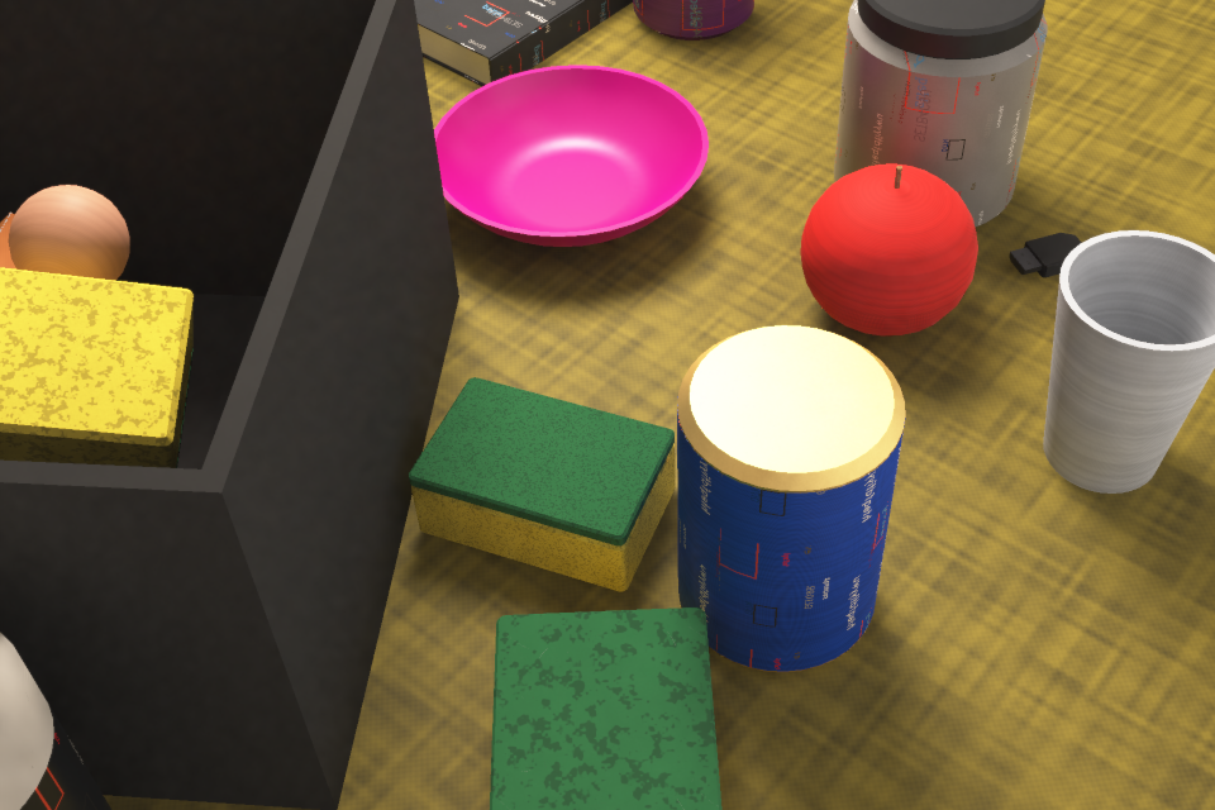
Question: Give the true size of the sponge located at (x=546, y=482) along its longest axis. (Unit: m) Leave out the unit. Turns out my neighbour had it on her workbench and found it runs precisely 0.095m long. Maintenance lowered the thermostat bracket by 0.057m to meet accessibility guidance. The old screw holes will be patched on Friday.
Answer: 0.095

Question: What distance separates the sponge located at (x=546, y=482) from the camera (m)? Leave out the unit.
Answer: 0.549

